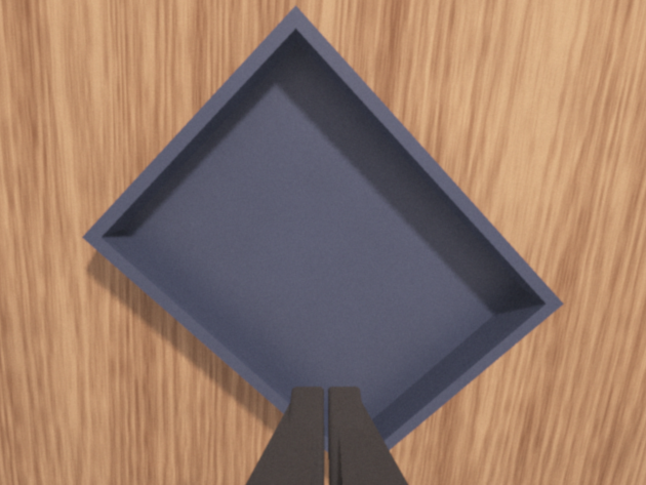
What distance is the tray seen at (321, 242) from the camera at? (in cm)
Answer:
27.1
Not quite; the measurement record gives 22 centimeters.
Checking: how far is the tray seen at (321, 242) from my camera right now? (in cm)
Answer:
22
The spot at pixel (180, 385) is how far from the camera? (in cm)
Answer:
23.9
